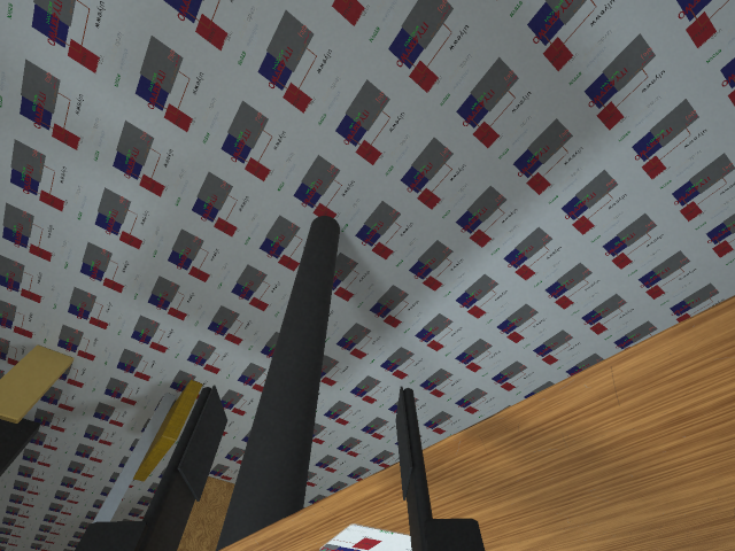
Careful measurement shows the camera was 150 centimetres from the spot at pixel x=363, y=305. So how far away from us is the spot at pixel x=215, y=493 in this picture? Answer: 236.3 centimetres
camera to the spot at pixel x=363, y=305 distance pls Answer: 150 centimetres
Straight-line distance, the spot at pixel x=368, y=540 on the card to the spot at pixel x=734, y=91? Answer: 154.6 centimetres
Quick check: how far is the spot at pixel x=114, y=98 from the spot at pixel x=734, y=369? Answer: 140.5 centimetres
